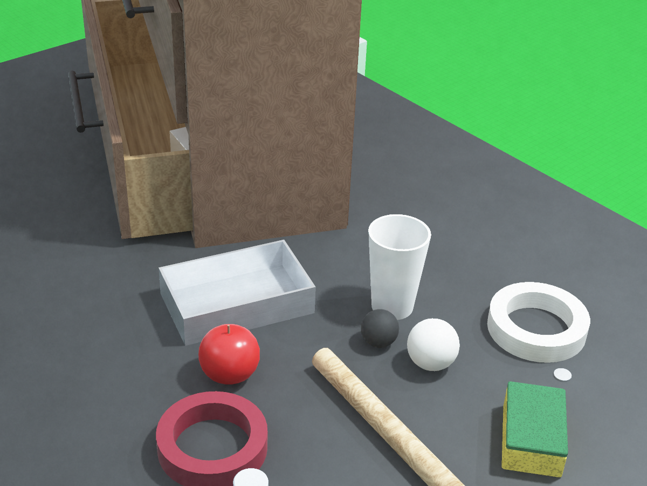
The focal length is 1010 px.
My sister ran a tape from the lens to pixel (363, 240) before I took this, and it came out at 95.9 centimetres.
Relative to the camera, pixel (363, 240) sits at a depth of 95.9 centimetres.
